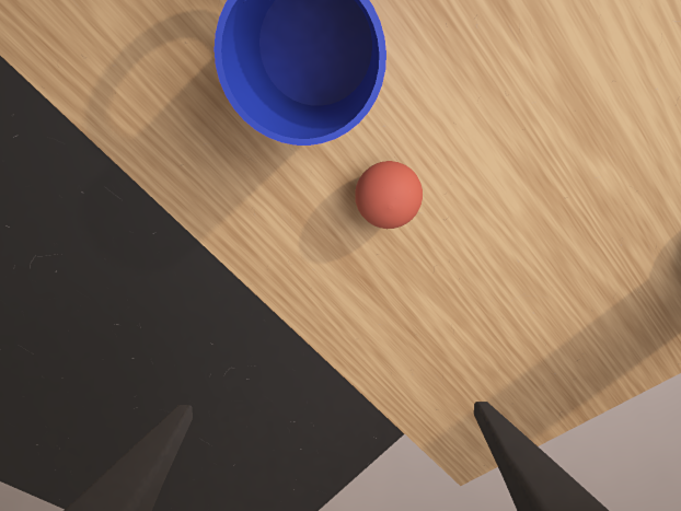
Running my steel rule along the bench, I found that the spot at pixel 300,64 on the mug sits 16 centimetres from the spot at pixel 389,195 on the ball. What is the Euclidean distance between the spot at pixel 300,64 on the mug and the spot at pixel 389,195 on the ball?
16 centimetres
